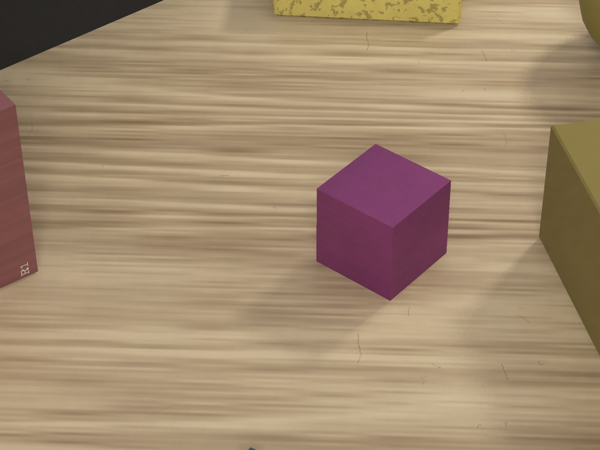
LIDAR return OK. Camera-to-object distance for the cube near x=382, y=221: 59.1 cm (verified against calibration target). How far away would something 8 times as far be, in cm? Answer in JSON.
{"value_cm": 472.8}
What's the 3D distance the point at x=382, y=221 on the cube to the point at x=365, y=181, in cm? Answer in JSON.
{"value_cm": 2.2}
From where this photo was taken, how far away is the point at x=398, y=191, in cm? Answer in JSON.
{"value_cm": 60.3}
